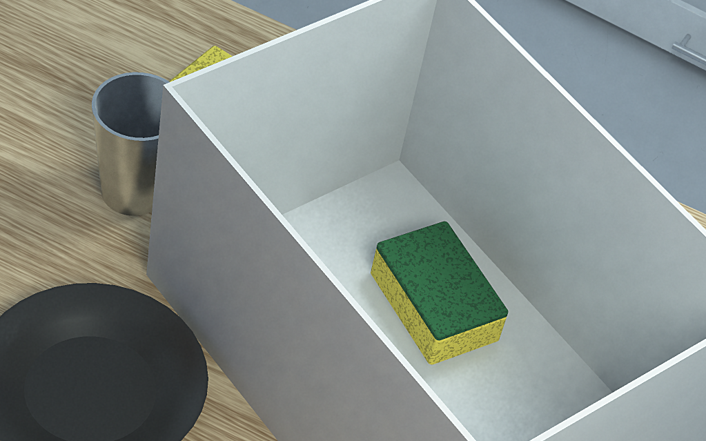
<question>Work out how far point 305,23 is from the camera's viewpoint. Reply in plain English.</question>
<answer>The camera sees point 305,23 at a depth of 2.61 meters.</answer>
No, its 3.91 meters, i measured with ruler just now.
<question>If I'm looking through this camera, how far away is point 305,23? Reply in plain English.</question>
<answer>The range from the camera to point 305,23 is 3.91 meters.</answer>
